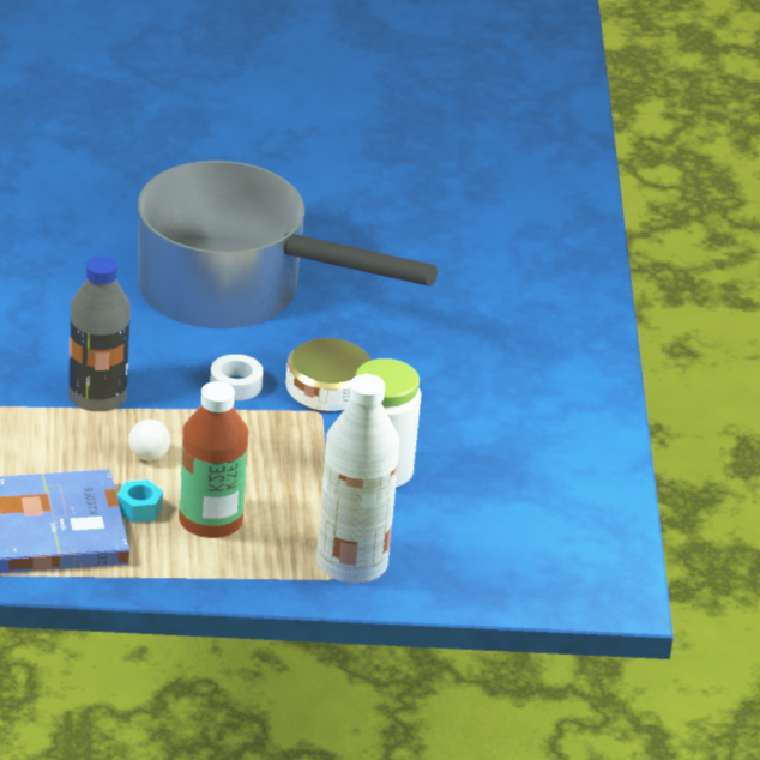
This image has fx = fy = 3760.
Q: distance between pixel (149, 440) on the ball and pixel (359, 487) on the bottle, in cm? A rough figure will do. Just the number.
27
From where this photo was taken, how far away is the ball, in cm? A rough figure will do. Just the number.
363
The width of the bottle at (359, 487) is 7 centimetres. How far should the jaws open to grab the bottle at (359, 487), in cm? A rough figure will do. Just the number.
7
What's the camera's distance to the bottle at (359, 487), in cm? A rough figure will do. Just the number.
373
